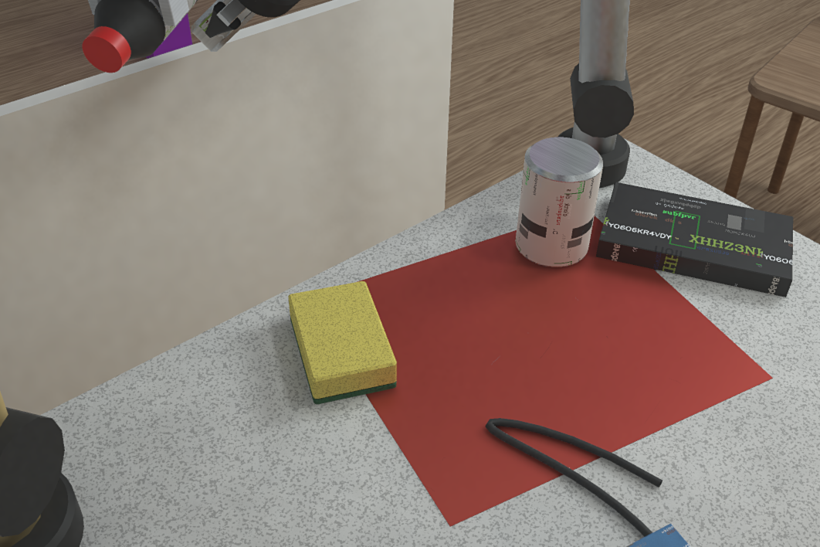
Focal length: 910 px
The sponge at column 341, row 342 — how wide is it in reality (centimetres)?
7.4
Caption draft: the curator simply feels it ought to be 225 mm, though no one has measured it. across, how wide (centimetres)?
7.4
